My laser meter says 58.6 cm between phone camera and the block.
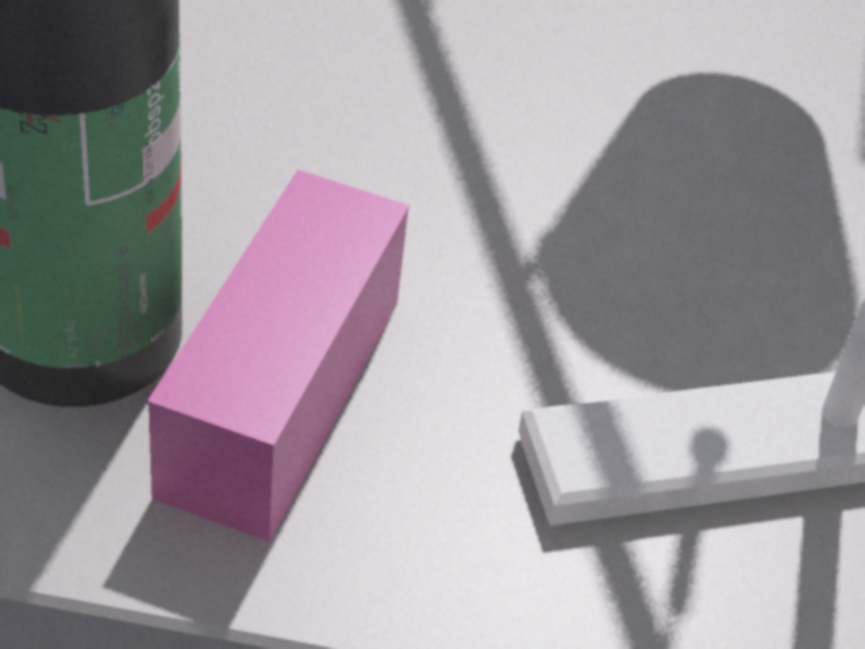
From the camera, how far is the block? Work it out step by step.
Distance from the camera = 58.6 cm, as given
No estimate is needed, so the answer is 58.6 cm.
